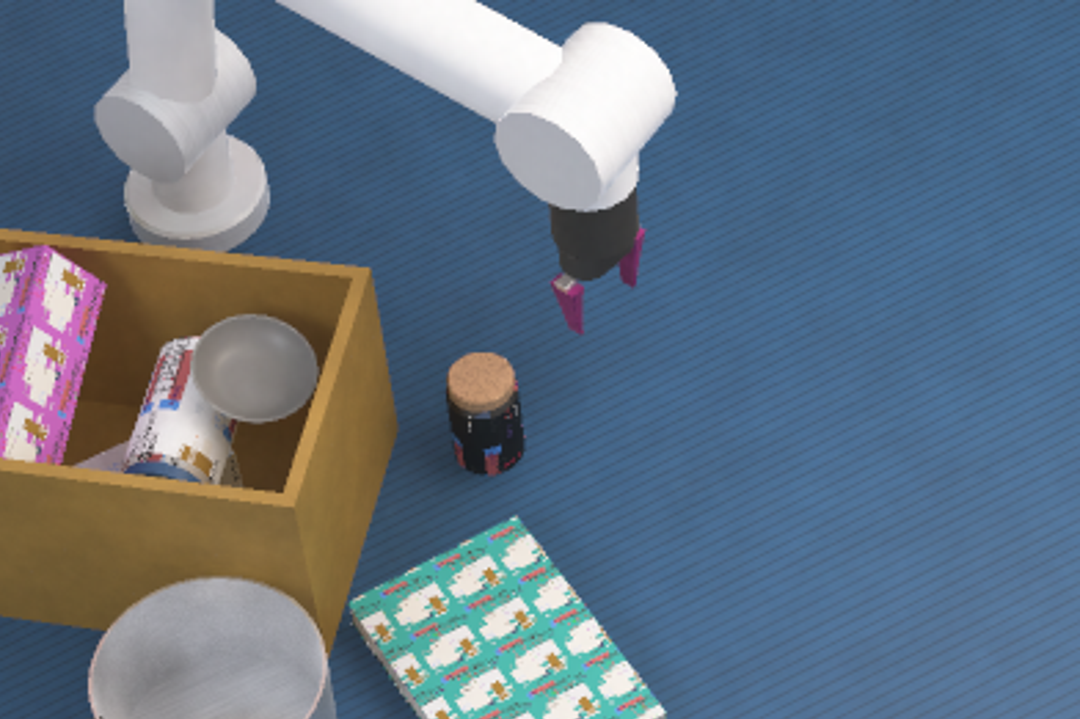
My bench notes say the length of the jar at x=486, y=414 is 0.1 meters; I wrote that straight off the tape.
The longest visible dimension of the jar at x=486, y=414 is 0.1 meters.
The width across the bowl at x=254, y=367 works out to 0.1 meters.
